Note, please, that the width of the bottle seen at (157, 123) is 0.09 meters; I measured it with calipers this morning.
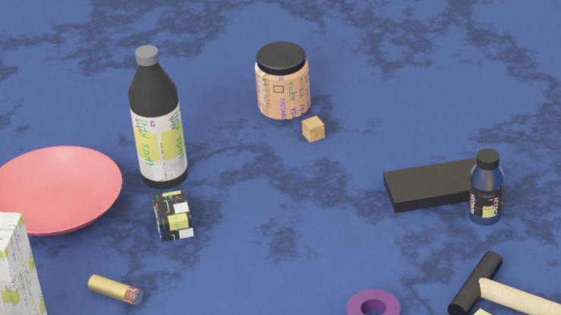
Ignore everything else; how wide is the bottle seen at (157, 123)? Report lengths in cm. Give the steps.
Real size = 9.0 cm (given)
There's nothing to calculate: the width is 9.0 cm.
